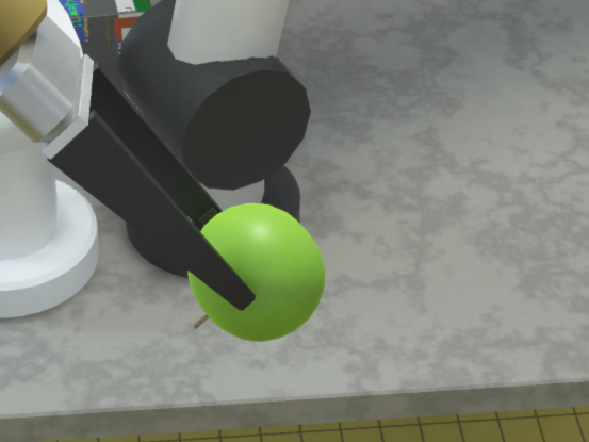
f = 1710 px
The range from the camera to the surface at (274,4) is 1.189 m.
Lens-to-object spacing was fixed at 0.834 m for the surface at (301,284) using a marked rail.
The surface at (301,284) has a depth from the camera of 0.834 m.
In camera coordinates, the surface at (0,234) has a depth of 1.301 m.
